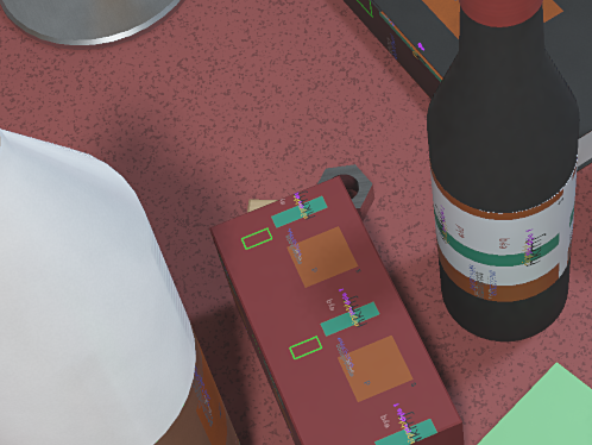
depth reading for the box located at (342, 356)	60.6 cm
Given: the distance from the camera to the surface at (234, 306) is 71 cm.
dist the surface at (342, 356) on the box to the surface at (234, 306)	11.6 cm
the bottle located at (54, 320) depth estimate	43.2 cm
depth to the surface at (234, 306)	71 cm
